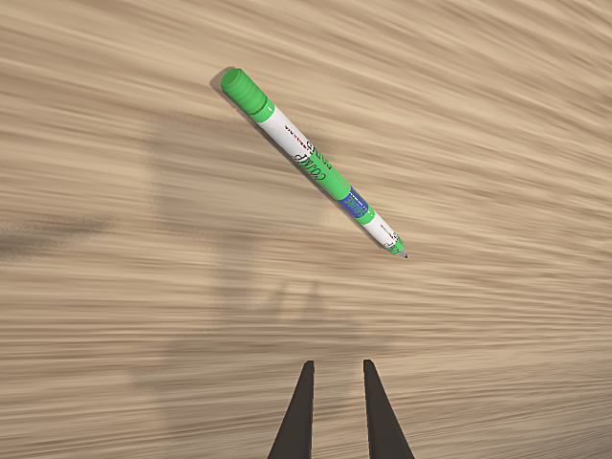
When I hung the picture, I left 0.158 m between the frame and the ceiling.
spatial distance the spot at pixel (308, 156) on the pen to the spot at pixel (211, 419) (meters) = 0.206
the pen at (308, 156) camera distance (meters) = 0.196
